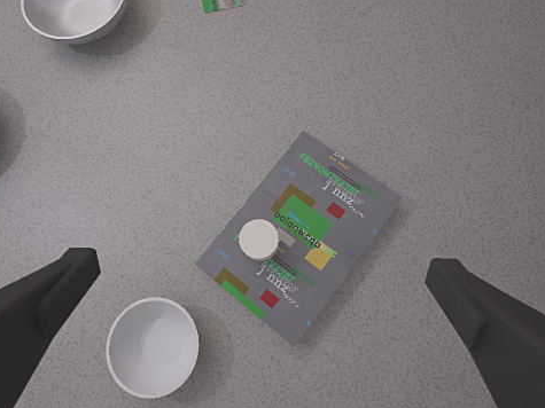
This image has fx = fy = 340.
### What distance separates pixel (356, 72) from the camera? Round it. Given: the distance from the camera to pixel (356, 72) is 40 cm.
40 cm

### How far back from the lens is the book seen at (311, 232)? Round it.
34 cm

